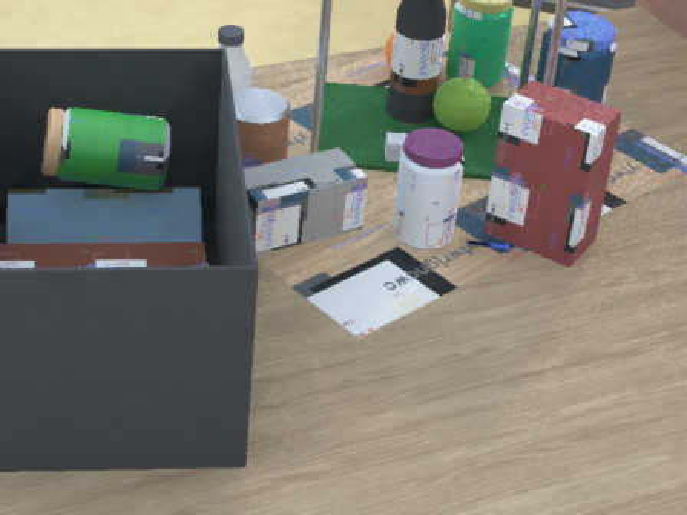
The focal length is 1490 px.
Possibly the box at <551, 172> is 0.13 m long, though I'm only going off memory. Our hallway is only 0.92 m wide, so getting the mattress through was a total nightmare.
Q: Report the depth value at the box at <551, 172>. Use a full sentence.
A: Measured from the camera, the box at <551, 172> is 1.56 m away.
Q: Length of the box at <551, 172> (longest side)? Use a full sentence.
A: The longest visible dimension of the box at <551, 172> is 0.18 m.
